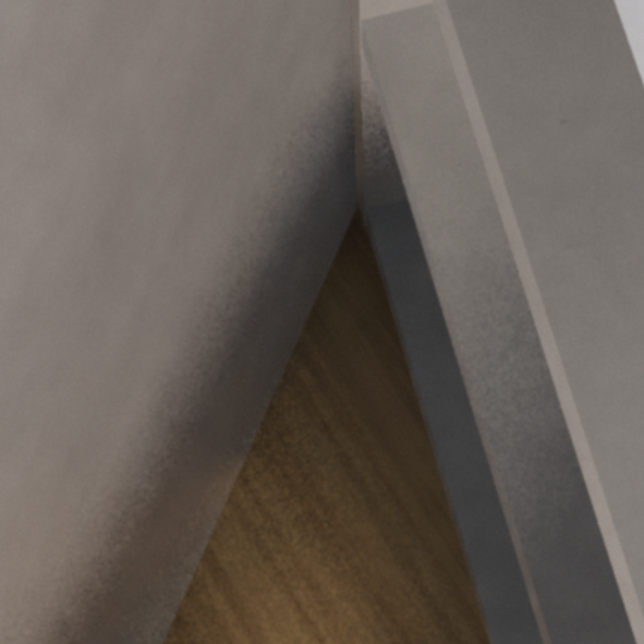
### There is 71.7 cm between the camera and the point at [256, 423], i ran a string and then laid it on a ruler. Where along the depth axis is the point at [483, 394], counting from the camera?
~55.7 cm

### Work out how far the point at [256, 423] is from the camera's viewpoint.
71.7 cm

